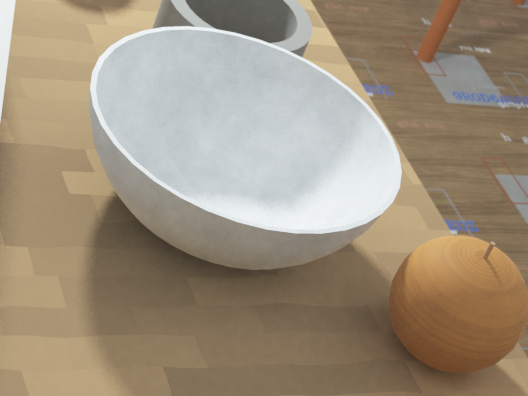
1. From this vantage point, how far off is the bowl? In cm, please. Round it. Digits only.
86
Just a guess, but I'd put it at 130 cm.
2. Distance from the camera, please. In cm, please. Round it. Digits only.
86
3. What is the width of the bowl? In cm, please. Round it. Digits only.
17
